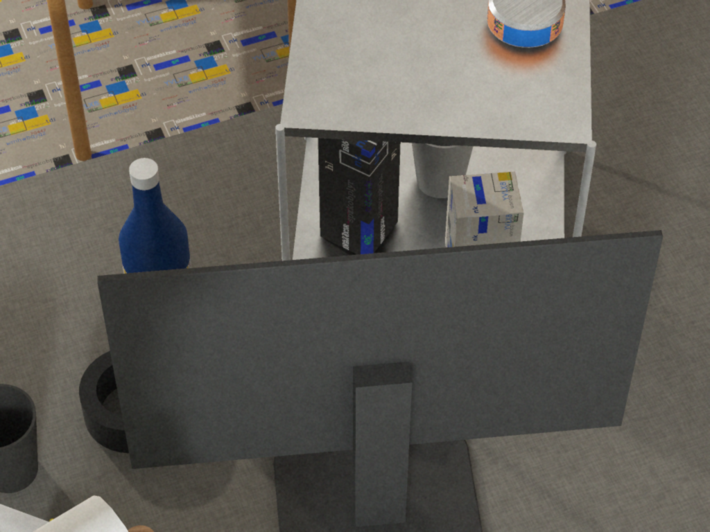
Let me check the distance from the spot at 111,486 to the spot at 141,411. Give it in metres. 0.24 m
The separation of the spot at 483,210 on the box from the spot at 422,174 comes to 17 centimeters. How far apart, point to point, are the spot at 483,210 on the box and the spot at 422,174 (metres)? 0.17 m
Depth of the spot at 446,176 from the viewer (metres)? 2.19 m
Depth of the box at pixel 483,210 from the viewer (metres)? 2.06 m
